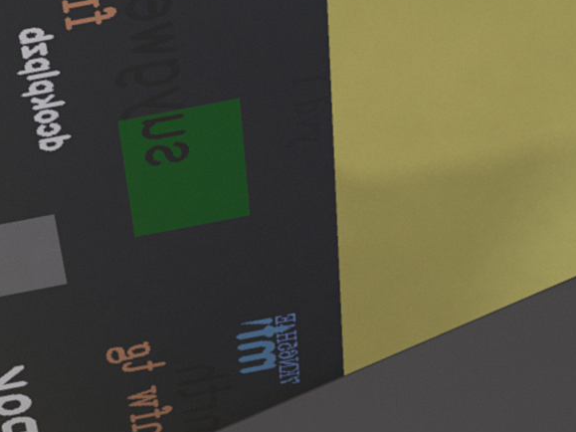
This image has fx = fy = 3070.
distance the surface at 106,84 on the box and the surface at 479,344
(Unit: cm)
10.6
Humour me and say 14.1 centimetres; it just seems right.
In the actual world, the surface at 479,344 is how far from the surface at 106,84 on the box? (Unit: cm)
10.6
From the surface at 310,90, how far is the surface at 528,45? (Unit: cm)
19.3
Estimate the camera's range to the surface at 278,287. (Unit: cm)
58.7
